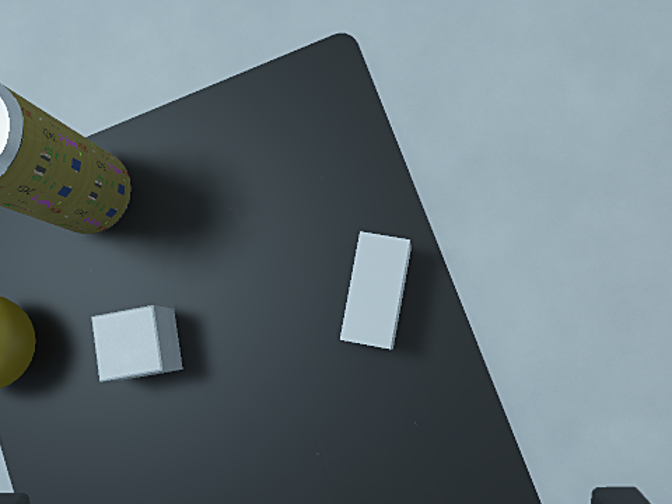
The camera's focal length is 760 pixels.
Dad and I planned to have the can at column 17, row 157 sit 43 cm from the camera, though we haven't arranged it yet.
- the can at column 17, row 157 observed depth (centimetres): 33.8
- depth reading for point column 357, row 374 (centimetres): 43.4
